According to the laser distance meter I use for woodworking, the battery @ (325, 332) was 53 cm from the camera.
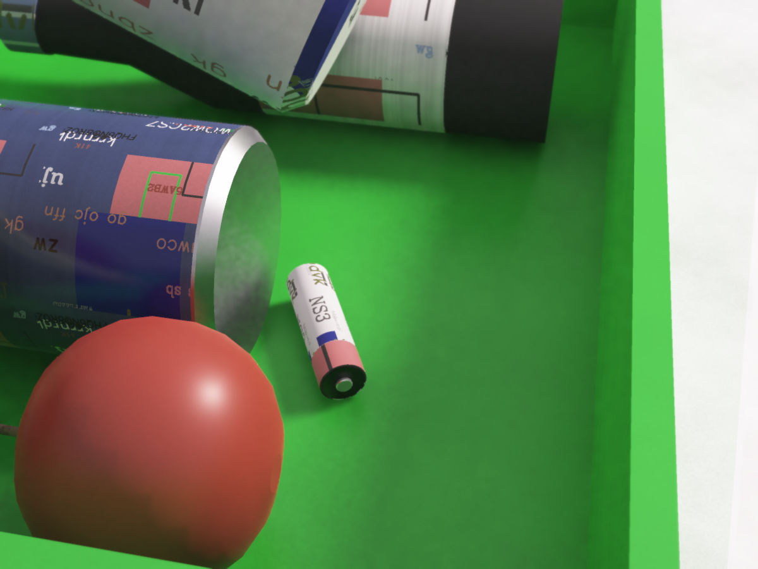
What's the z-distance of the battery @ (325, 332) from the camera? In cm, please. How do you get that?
Depth ≈ 53.0 cm (as stated)
Answer: 53.0 cm
